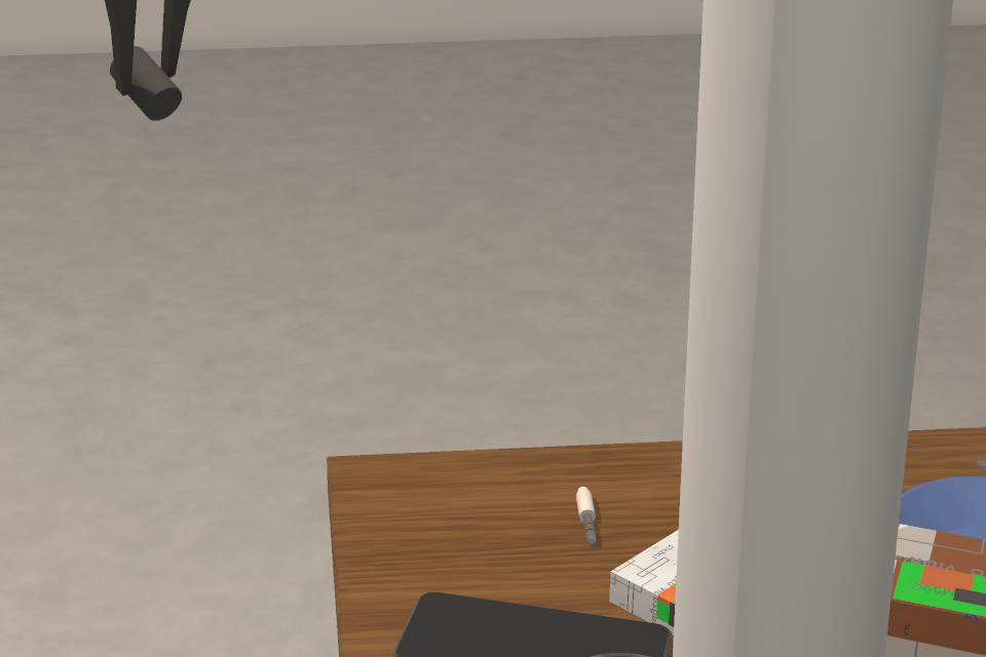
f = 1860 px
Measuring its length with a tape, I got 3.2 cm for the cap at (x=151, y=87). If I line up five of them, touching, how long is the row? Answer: 16 cm
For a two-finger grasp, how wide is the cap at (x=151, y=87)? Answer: 2.2 cm
